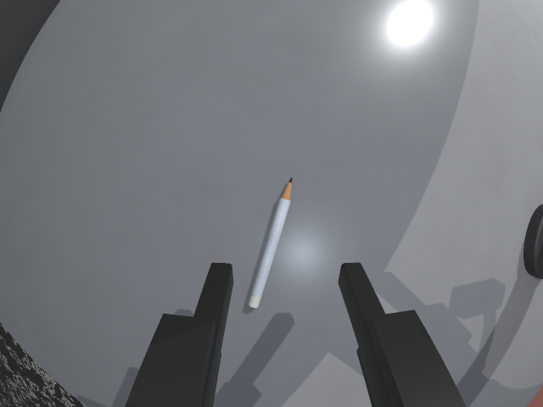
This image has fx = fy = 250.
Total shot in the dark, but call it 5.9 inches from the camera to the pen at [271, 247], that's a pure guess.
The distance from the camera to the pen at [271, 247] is 7.1 inches.
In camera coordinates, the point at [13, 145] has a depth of 7.4 inches.
